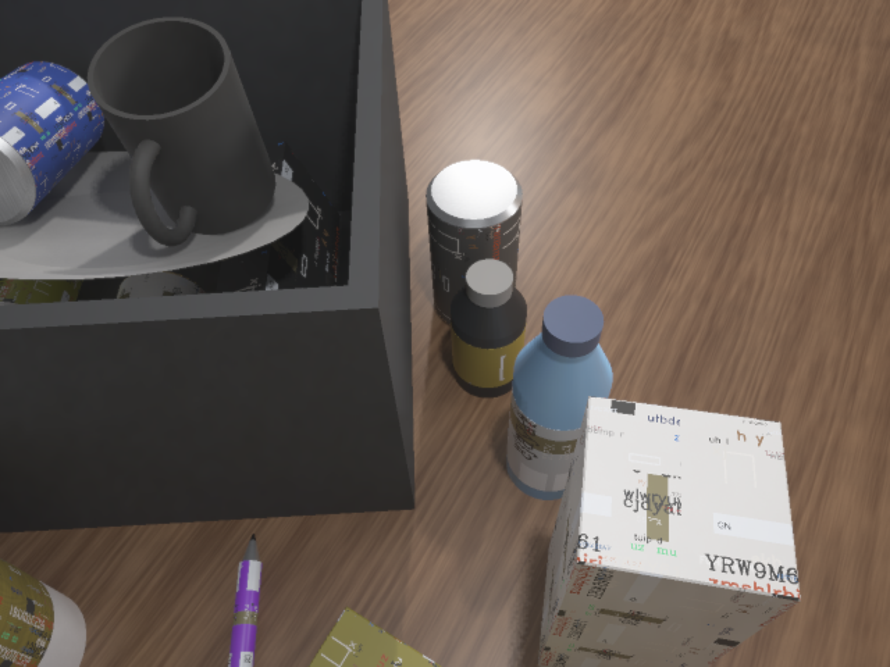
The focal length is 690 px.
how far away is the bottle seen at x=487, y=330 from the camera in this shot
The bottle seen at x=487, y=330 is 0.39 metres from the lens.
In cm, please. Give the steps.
Depth = 39.0 cm (given)
So the depth is 39.0 cm.
